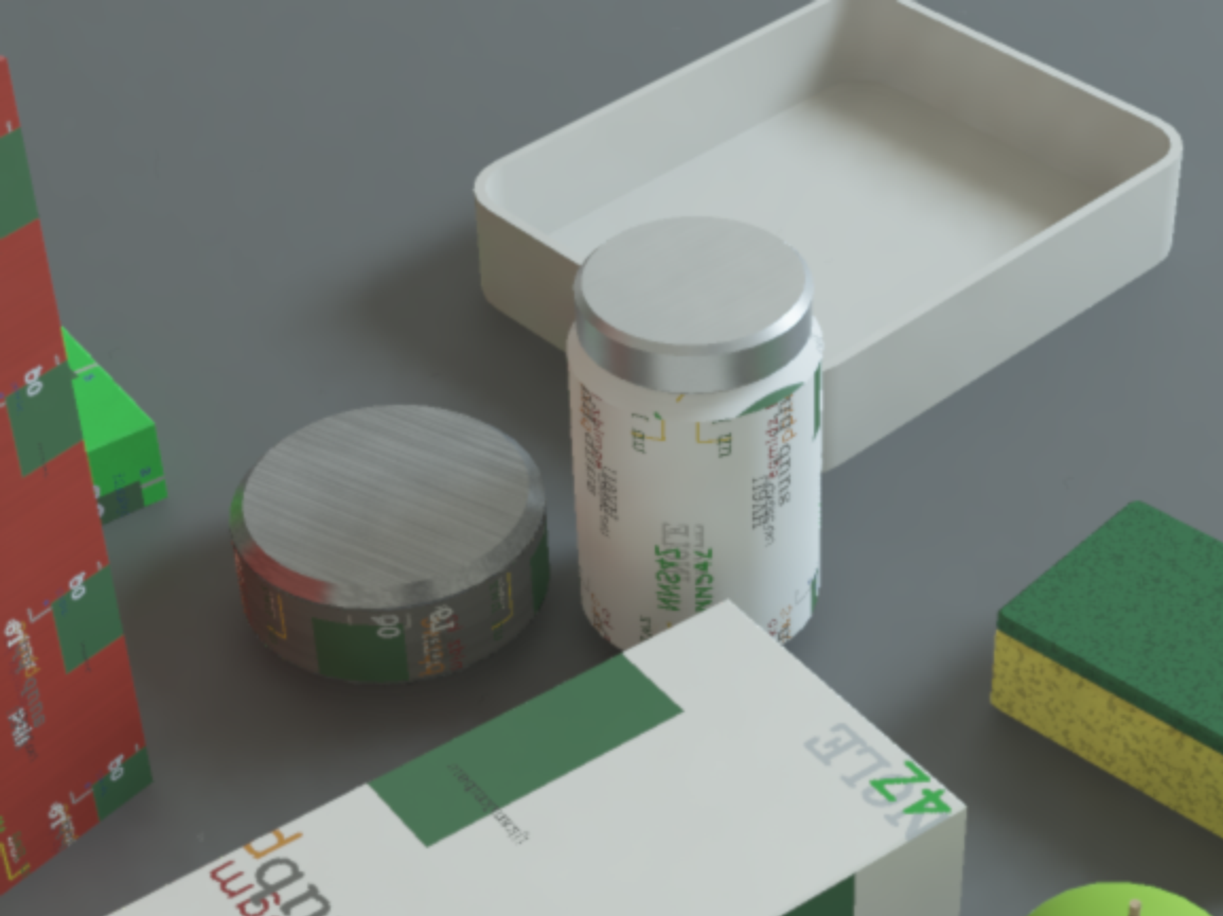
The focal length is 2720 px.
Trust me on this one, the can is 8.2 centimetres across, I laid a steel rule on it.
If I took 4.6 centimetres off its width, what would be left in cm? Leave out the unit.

3.6

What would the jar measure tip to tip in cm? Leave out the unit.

10.1

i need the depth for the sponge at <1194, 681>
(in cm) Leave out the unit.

67.3

